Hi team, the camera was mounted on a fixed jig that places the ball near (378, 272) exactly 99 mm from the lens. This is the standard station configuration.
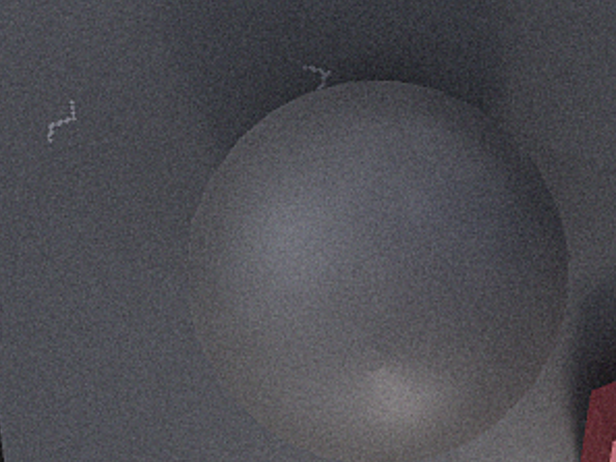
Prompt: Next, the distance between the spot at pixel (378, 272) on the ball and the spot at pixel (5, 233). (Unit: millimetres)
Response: Straight-line distance, the spot at pixel (378, 272) on the ball to the spot at pixel (5, 233): 92 mm.

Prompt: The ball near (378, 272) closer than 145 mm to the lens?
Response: yep

